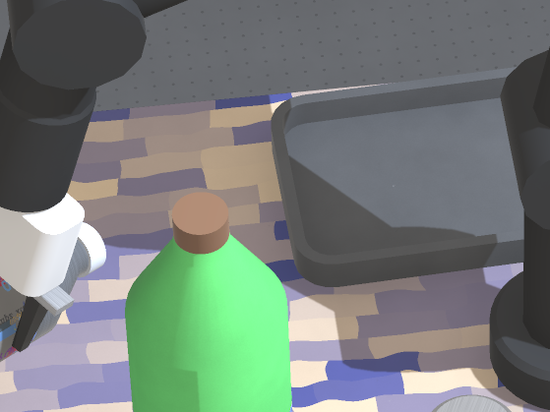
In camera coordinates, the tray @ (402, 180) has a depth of 10.3 ft.
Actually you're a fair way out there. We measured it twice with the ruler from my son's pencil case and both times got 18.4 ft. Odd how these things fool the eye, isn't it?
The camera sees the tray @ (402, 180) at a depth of 18.4 ft.
